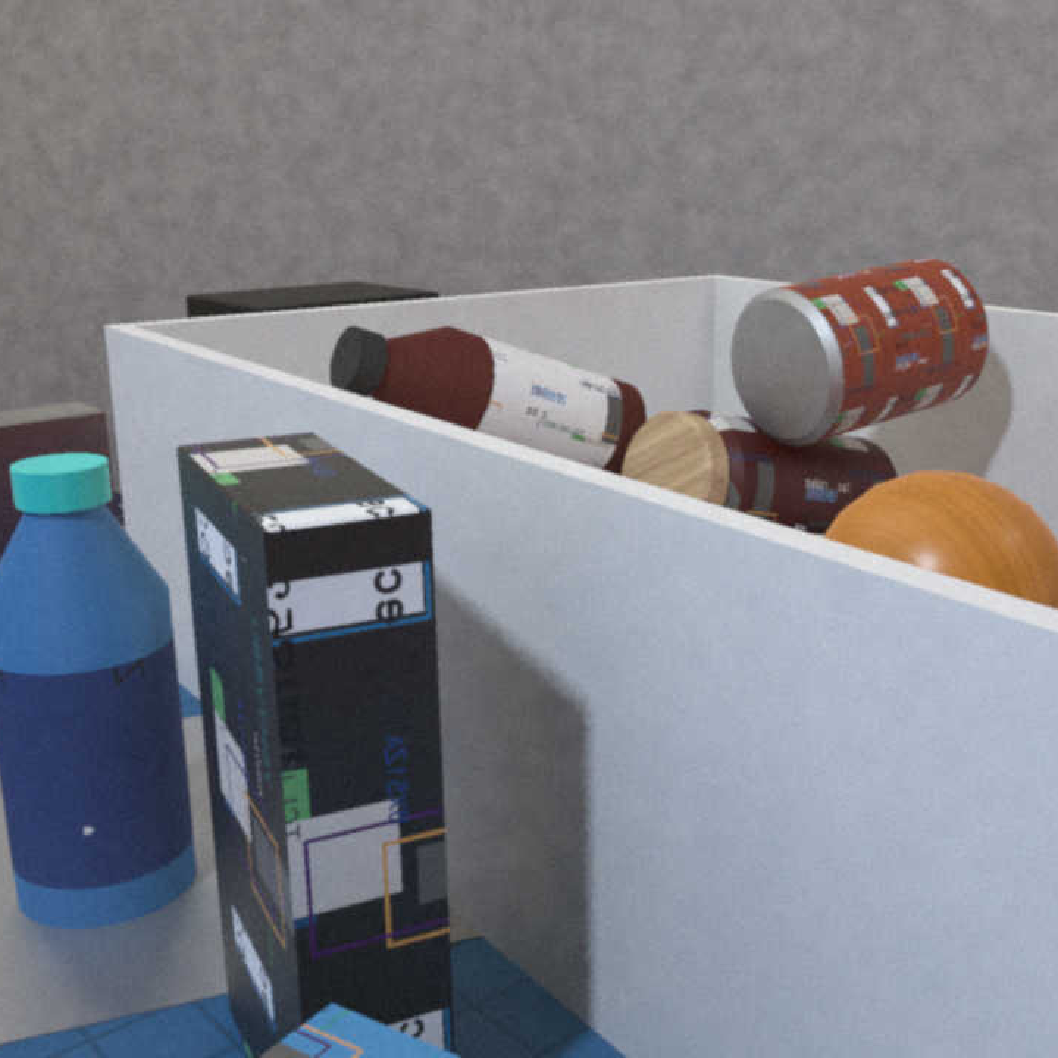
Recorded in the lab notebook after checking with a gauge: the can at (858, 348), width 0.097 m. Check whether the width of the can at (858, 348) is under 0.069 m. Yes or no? No.
